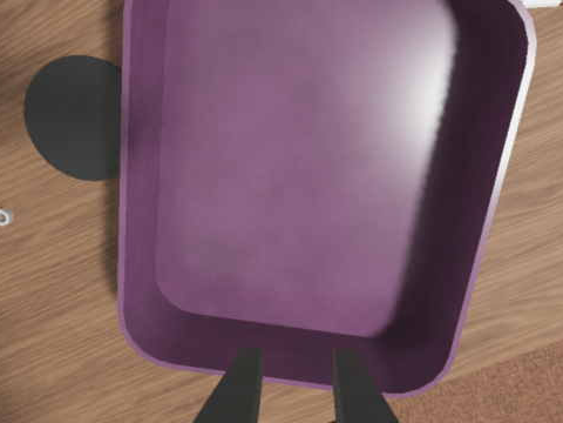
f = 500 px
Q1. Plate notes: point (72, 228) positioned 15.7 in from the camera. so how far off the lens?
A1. 15.7 in.

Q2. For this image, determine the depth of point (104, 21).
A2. Roughly 13.7 in.

